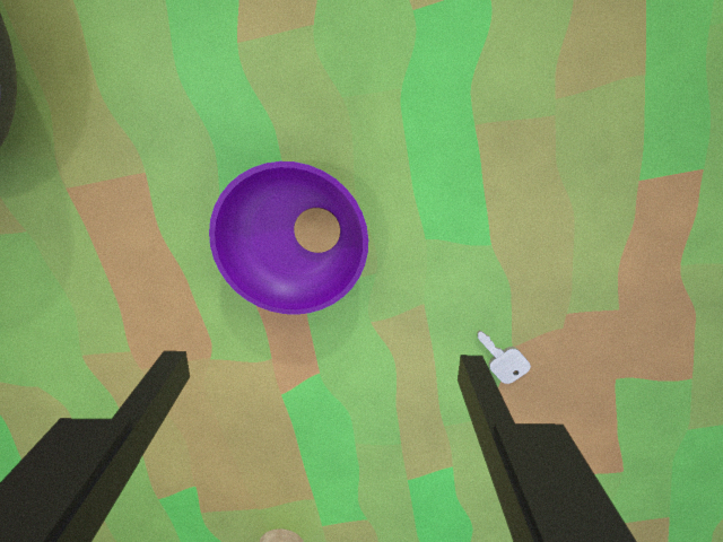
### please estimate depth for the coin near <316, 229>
Roughly 240 mm

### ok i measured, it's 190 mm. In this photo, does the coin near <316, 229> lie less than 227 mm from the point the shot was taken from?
Yes

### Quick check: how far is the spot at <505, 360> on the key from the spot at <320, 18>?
Roughly 174 mm

